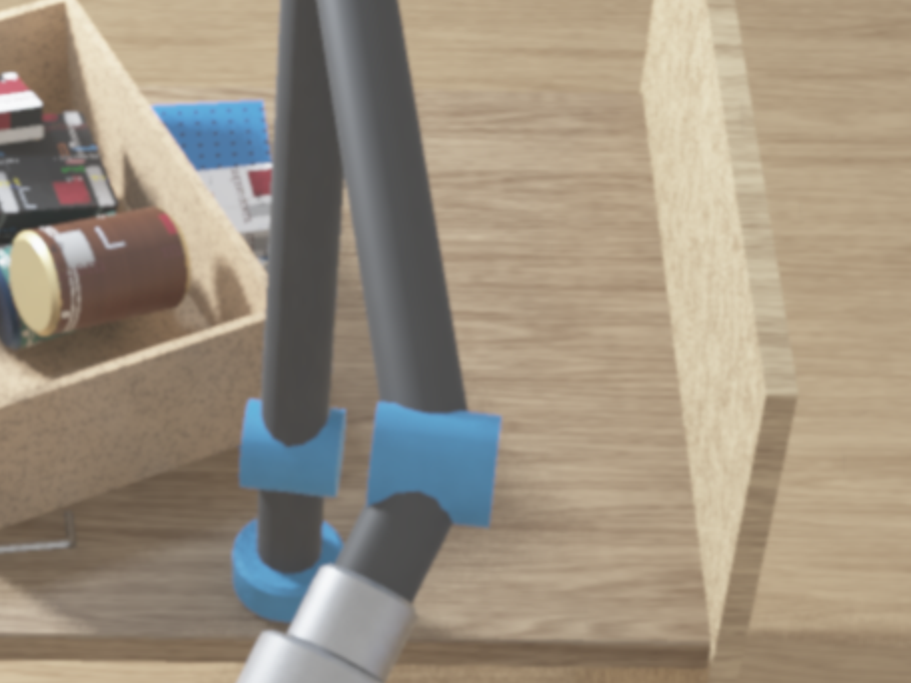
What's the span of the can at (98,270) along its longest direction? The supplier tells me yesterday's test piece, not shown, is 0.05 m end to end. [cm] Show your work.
Distance ≈ 213.9 cm
Edge pixels: (13, 288), (188, 253)
Apparent span = √((188 - 13)² + (288 - 253)²) = 178 px
Focal length ≈ 3050 px
Real span = distance · apparent span / focal length = 213.9 · 178 / 3050 = 12.5 cm
